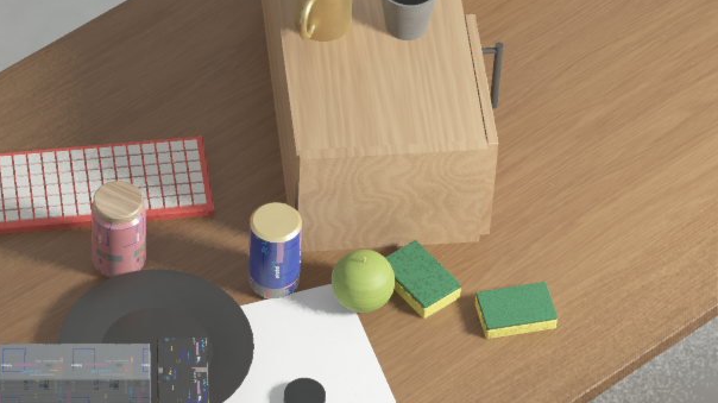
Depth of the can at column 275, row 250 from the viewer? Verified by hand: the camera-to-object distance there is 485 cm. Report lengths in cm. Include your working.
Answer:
Distance from the camera ~ 485.0 cm (as stated)
So the depth is 485.0 cm.
